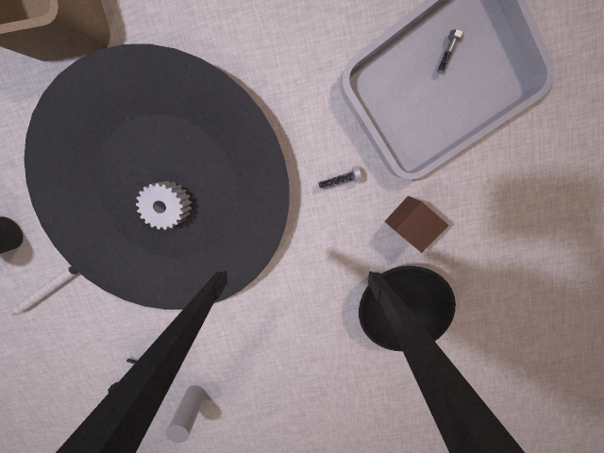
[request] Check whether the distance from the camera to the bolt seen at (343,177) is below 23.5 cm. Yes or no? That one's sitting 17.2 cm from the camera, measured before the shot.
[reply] Yes
